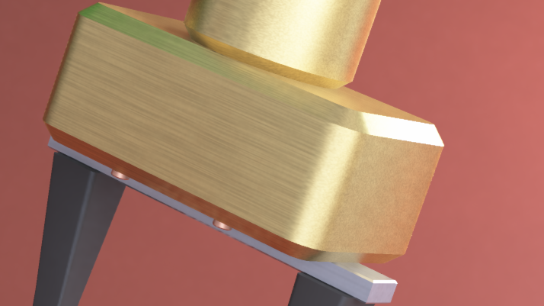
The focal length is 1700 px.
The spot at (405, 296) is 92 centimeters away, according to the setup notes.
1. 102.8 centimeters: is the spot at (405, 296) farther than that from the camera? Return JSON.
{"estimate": false}
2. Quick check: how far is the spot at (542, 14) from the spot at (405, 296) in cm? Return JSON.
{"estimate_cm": 31.5}
